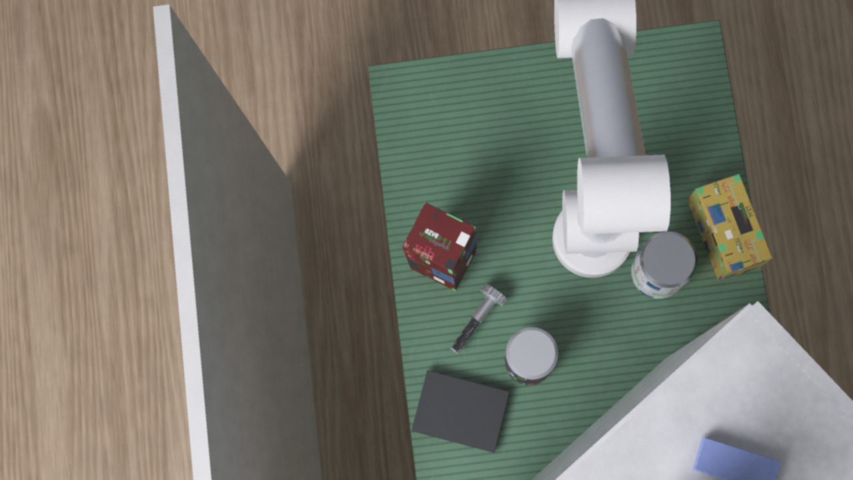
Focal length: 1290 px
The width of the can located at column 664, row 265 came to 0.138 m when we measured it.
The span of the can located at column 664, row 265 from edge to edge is 0.138 m.
